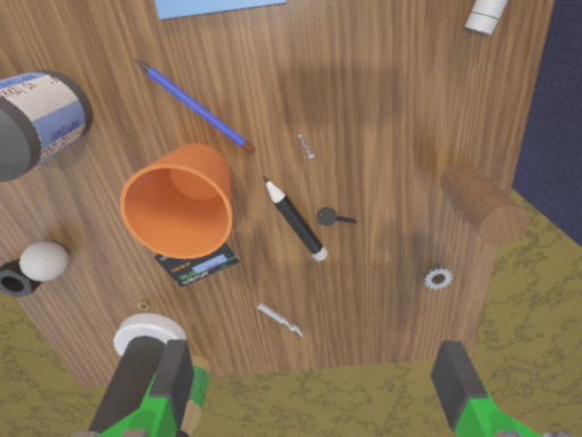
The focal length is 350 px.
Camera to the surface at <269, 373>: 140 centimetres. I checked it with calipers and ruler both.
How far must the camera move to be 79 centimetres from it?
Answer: 61 centimetres
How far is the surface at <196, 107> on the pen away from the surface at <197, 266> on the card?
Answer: 13.8 centimetres
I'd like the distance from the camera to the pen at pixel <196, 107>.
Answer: 22.7 centimetres
